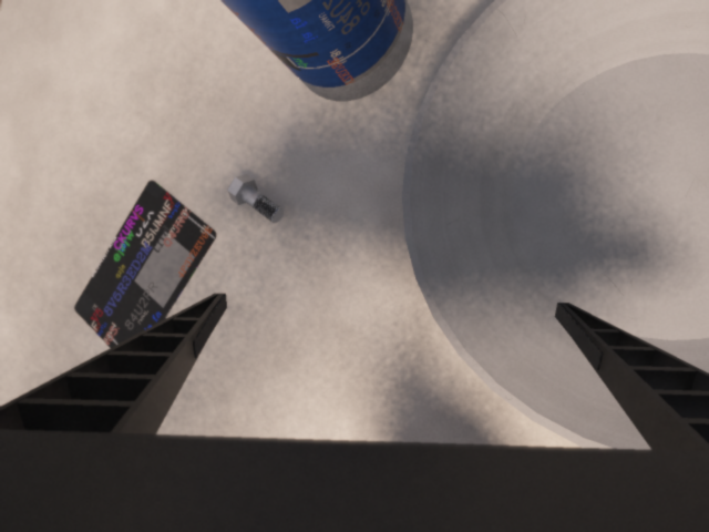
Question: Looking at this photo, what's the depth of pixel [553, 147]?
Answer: About 18.2 centimeters.

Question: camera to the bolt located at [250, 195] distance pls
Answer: About 21.9 centimeters.

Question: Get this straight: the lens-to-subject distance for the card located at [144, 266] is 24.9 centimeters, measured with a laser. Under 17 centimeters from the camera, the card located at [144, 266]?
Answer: Nope.

